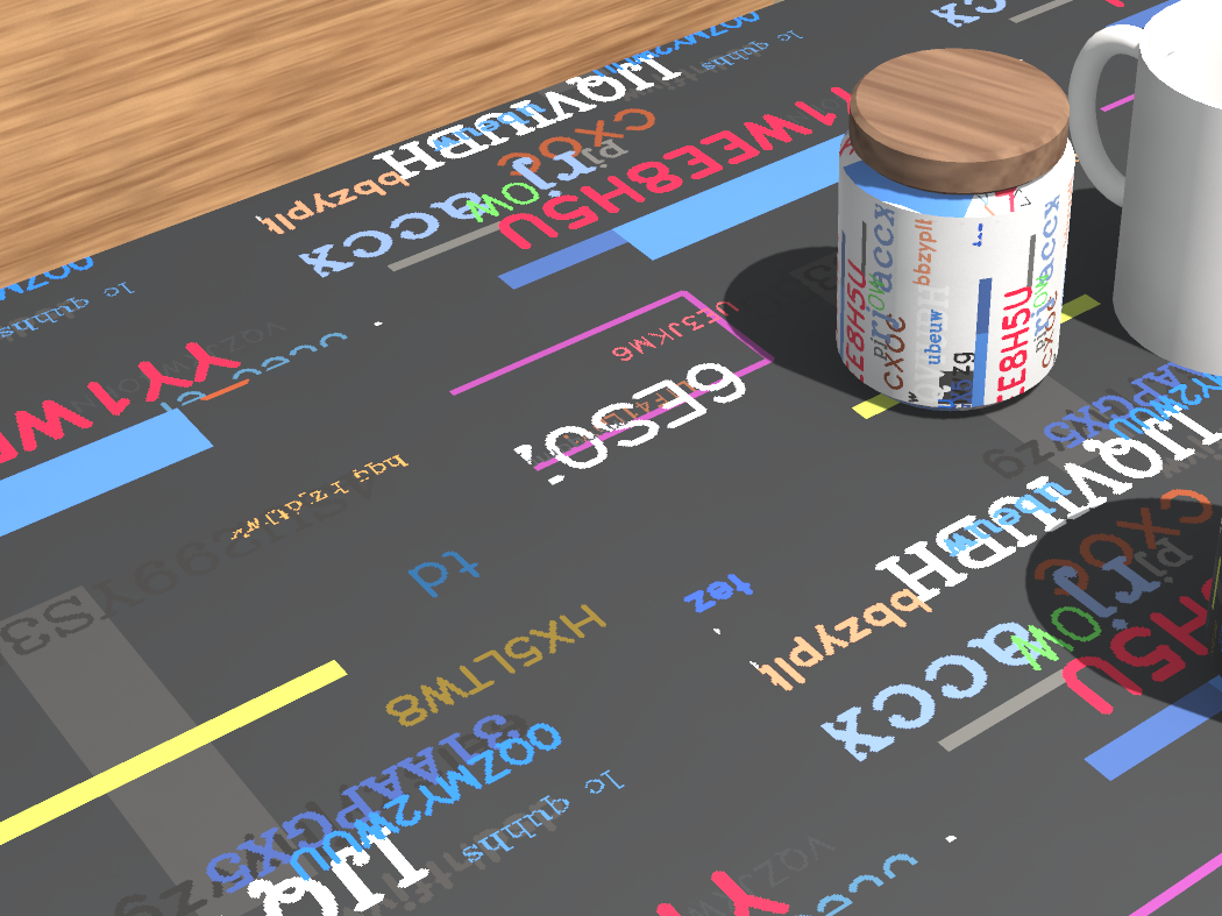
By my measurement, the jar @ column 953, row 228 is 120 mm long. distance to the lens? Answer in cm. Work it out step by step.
True size = 12.0 cm, as given
Edge pixels: (950, 410), (959, 49)
Apparent size = sqrt((959 - 950)^2 + (410 - 49)^2) = 361 px
Focal length ≈ 2310 px
Distance from the camera = focal length * true size / apparent size = 2310 * 12.0 / 361 = 76.8 cm
